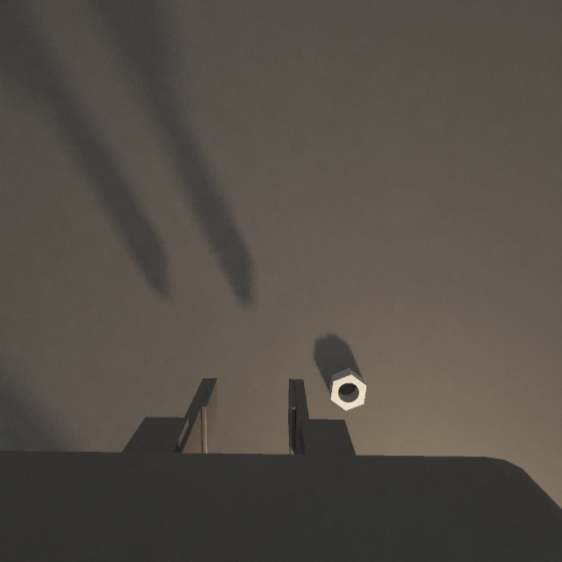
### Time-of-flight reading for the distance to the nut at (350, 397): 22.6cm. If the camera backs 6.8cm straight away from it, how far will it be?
Going by the figure you gave, it's 29.4cm.

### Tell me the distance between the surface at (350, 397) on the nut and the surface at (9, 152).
Straight line: 25.8cm.

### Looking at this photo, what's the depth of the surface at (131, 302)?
Depth: 22.8cm.

